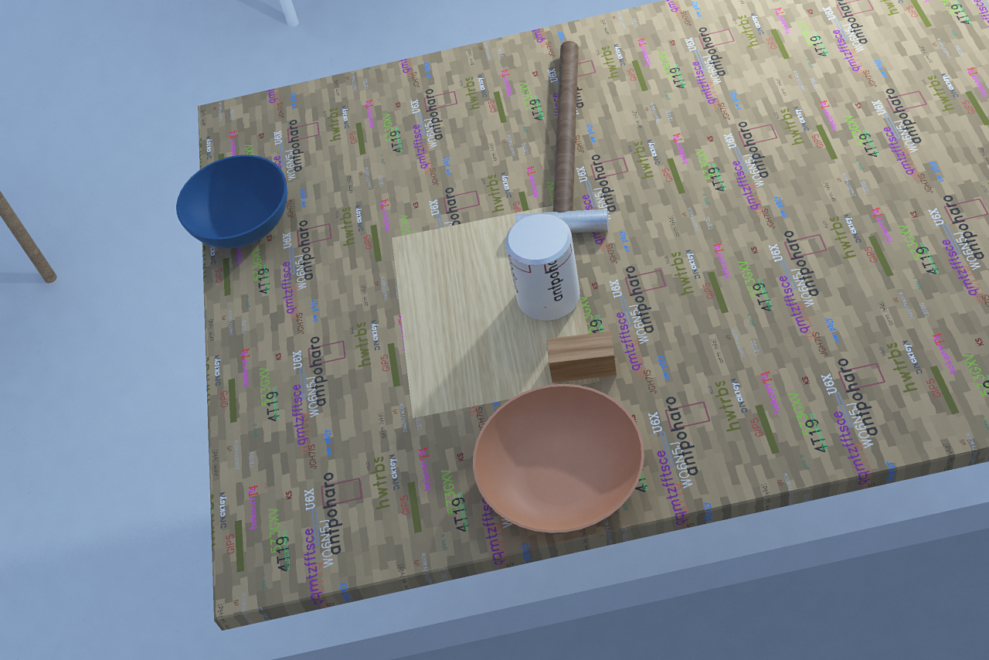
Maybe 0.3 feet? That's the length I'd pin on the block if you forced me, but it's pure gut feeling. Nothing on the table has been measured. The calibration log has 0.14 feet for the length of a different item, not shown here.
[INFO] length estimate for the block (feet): 0.2
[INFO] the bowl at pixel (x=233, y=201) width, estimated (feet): 0.5
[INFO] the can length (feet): 0.4
